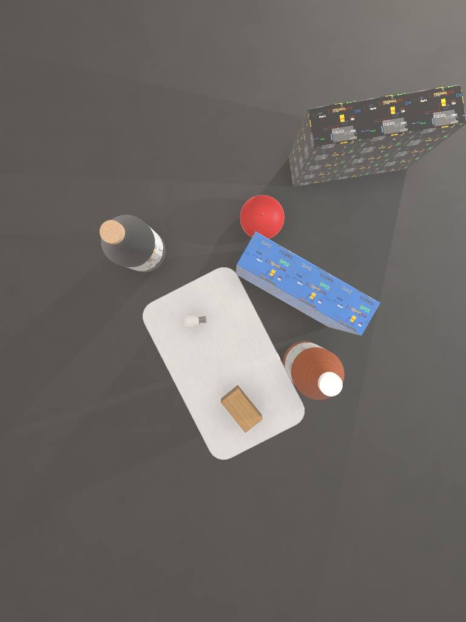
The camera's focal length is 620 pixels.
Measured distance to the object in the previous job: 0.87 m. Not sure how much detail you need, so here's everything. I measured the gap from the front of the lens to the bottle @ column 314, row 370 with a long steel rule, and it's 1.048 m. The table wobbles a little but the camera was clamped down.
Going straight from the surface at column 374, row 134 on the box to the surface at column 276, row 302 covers 0.451 m.
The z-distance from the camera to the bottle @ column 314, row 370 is 1.048 m.
